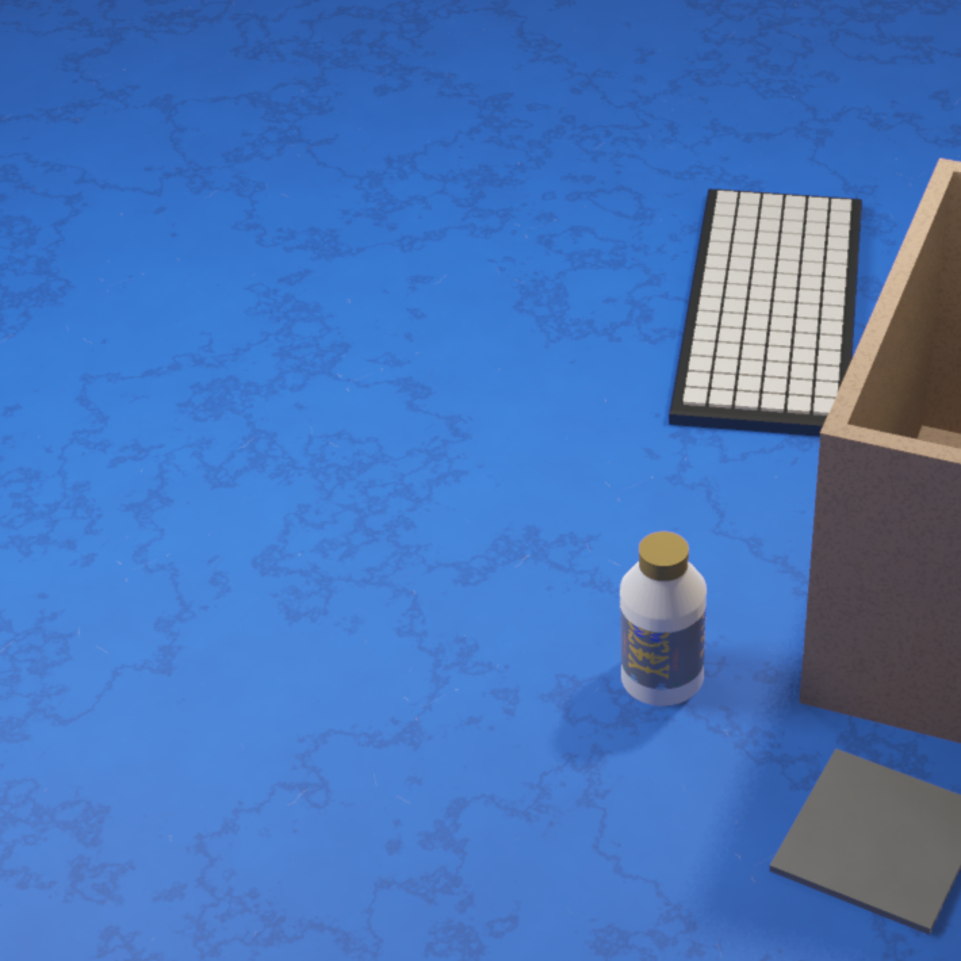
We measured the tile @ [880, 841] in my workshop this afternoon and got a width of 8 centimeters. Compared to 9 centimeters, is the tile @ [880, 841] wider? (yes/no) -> no
